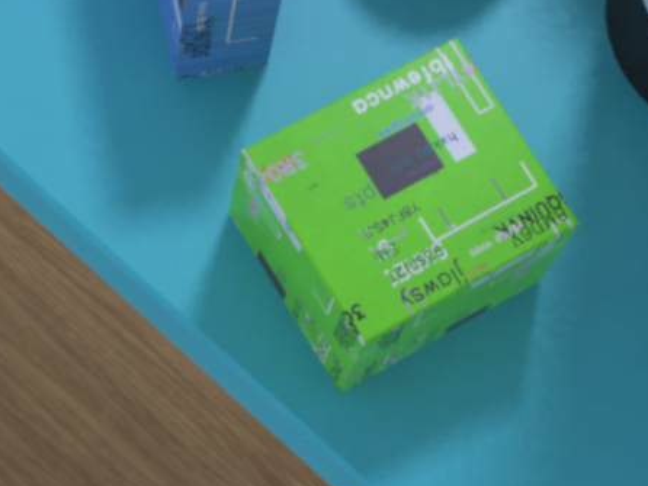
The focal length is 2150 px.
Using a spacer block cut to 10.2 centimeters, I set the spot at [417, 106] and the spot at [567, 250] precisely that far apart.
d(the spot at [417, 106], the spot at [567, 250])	10.2 centimeters
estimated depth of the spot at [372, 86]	77.9 centimeters
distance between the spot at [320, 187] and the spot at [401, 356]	8.5 centimeters
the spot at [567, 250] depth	84.1 centimeters
